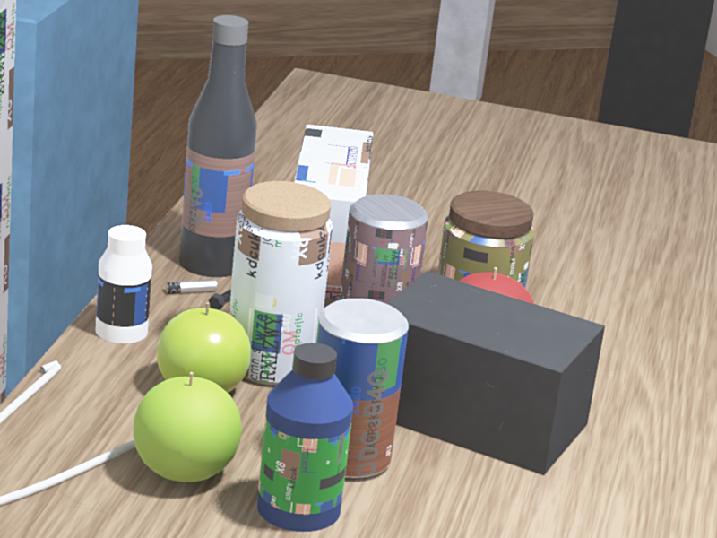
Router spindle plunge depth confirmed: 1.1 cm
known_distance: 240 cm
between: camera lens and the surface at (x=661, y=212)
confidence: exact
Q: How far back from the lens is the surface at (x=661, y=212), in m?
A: 2.4 metres
